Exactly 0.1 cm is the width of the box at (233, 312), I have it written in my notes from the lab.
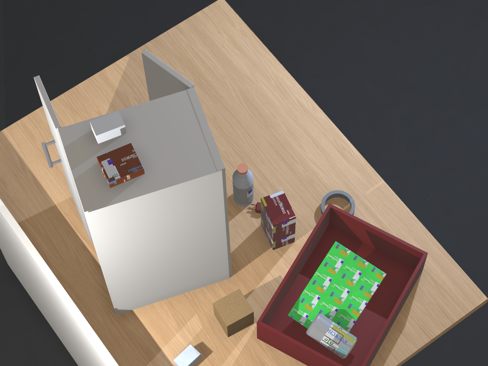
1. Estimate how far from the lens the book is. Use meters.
Depth: 3.23 m.
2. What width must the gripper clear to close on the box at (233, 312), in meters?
That 0.1 cm doesn't fit this picture. I'd estimate 0.1 m.
